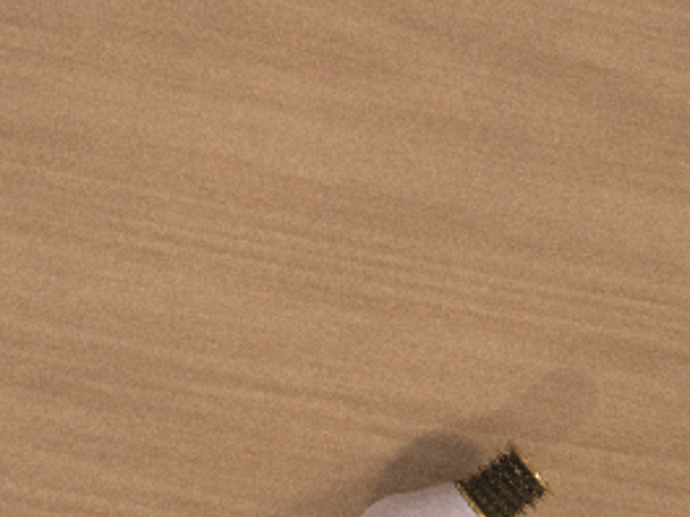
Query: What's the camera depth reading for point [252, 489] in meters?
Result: 0.19 m
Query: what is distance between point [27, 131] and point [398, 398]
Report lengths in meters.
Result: 0.077 m
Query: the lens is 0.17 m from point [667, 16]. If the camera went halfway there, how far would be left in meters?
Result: 0.085 m
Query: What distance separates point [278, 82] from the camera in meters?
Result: 0.162 m
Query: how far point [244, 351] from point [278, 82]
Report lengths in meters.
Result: 0.042 m
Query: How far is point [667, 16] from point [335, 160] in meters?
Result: 0.052 m
